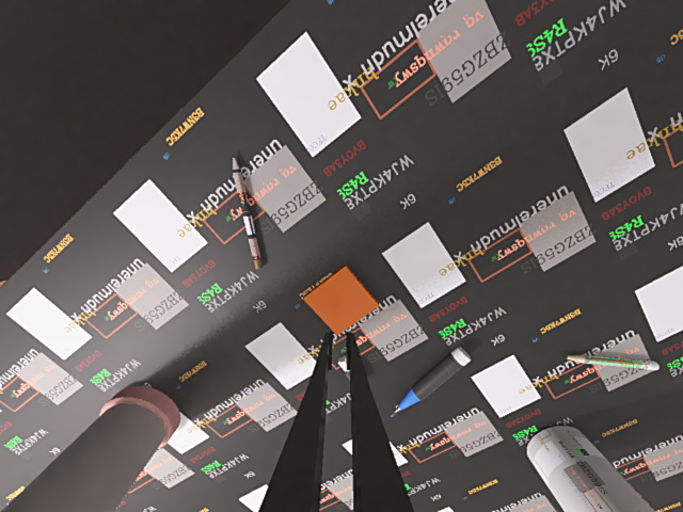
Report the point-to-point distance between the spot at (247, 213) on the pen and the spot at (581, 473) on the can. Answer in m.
Around 0.453 metres.
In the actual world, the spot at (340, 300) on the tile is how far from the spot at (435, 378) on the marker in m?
Around 0.145 metres.
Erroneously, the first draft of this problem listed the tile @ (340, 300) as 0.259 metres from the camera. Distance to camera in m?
Around 0.267 metres.
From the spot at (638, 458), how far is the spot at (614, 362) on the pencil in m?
Around 0.19 metres.
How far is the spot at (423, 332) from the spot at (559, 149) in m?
Around 0.222 metres.
